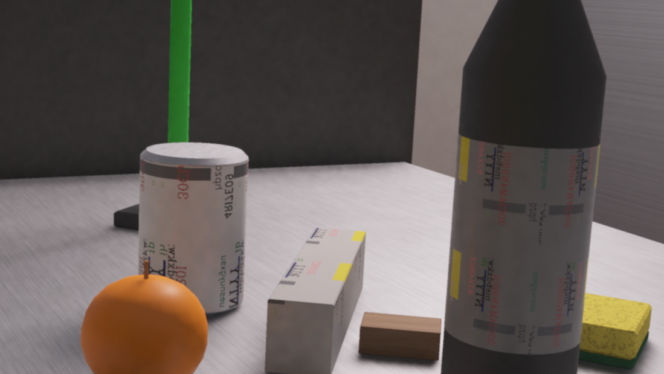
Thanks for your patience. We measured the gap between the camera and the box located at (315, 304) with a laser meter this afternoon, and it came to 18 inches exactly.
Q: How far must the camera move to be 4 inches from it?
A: 14 inches.
